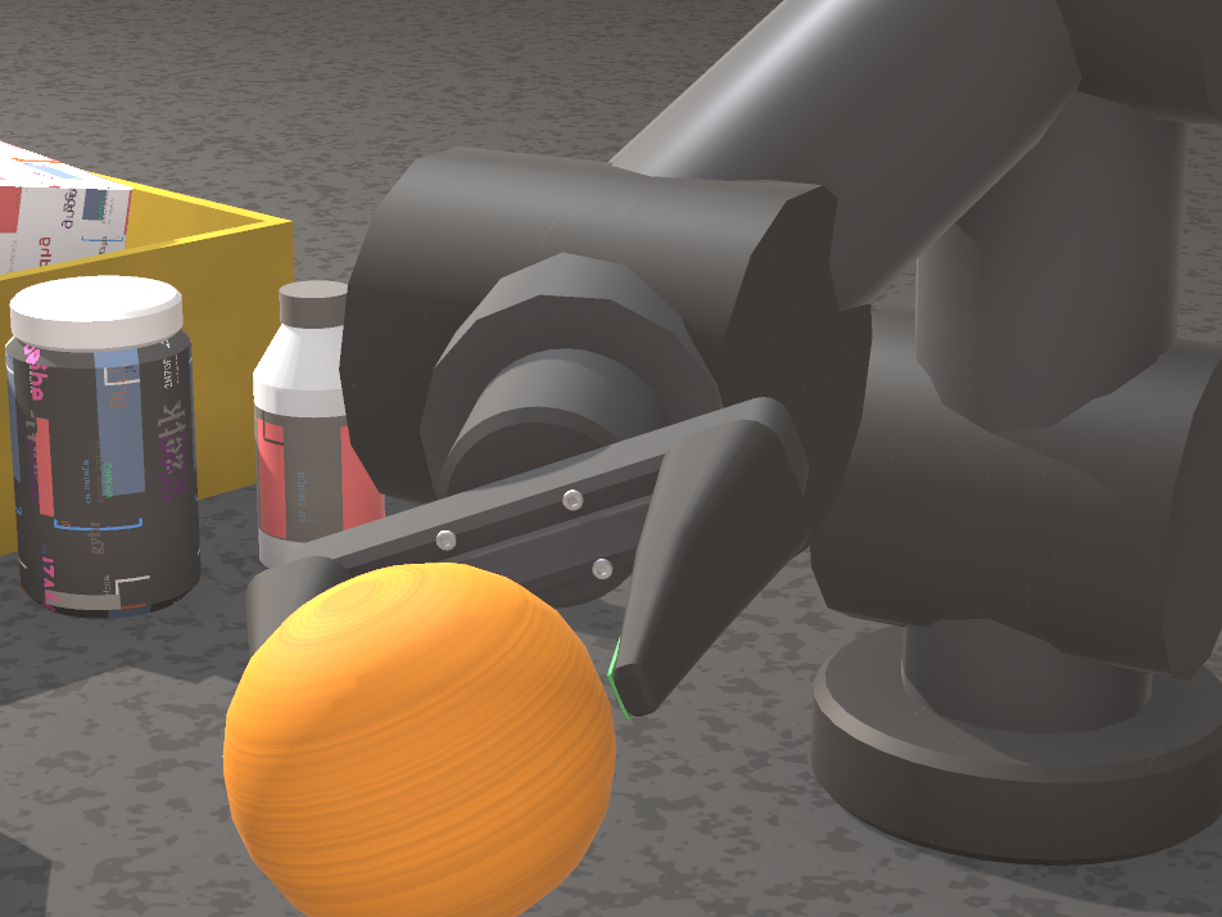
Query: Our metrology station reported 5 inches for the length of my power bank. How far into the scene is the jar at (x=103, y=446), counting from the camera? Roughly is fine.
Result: Roughly 41 inches.
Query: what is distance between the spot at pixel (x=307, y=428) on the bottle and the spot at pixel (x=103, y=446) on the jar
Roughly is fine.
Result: Roughly 4 inches.
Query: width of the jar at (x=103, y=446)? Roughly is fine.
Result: Roughly 3 inches.
